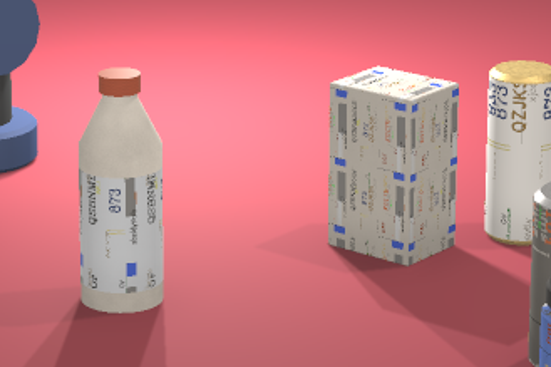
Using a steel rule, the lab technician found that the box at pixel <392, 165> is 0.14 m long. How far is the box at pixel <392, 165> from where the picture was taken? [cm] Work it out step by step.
True size = 14.0 cm (your figure)
Endpoints: (390, 260), (395, 70)
Apparent size = sqrt((395 - 390)^2 + (260 - 70)^2) = 190 px
Focal length ≈ 2470 px
Depth = focal length * true size / apparent size = 2470 * 14.0 / 190 = 182.0 cm
